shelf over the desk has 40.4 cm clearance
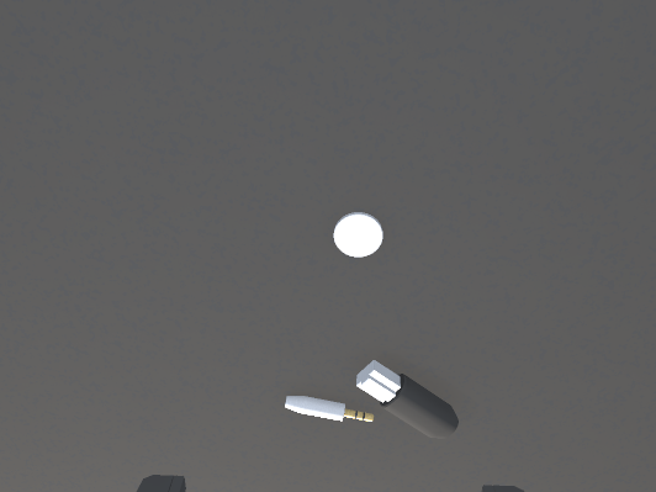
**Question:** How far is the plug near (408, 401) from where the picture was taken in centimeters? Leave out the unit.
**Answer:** 24.6

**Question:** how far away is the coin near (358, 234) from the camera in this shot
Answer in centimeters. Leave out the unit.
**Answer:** 22.1

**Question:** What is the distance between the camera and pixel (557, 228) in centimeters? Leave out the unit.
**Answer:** 21.7

